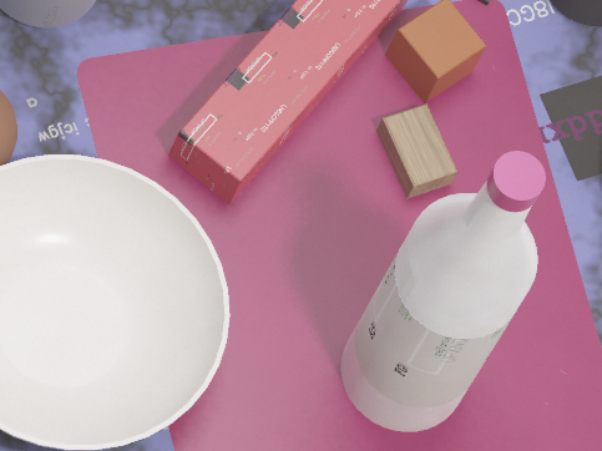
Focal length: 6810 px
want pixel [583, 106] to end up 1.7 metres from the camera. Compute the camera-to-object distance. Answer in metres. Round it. 4.2
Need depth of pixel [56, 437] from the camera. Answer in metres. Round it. 4
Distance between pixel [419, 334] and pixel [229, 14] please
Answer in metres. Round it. 0.3
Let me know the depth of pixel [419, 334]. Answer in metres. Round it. 3.9
